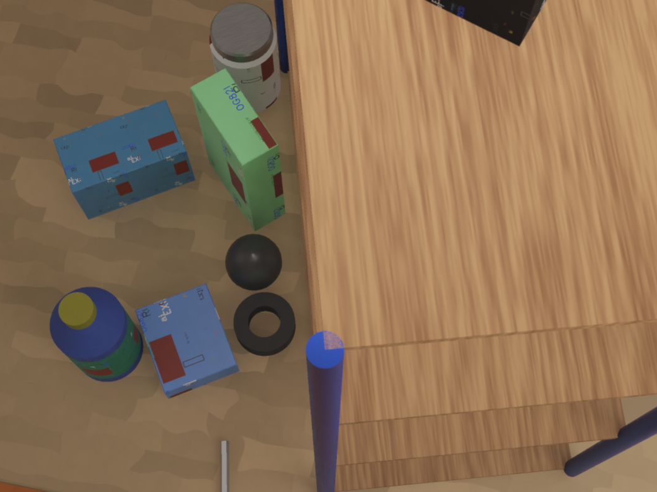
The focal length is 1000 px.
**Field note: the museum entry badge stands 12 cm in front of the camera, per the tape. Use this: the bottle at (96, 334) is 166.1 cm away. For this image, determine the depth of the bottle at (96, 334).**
166.1 cm

